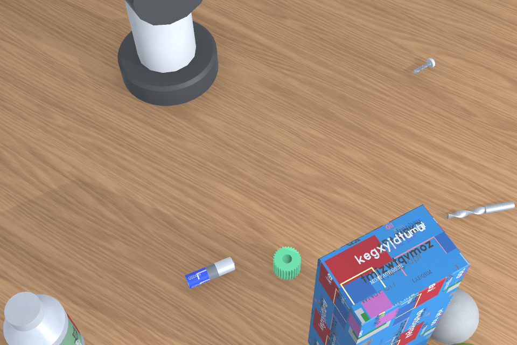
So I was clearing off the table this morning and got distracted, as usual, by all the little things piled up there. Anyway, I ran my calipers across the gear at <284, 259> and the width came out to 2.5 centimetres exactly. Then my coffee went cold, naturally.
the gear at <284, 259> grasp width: 2.5 centimetres.
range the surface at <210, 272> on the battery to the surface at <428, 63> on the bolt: 34.4 centimetres.
